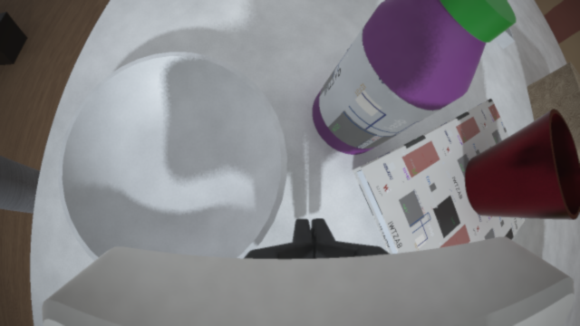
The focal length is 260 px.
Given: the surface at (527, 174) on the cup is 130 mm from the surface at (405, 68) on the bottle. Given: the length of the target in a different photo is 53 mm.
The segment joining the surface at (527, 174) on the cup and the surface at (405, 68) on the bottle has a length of 130 mm.
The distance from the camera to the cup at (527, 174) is 126 mm.
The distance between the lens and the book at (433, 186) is 188 mm.
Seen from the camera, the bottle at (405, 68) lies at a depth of 95 mm.
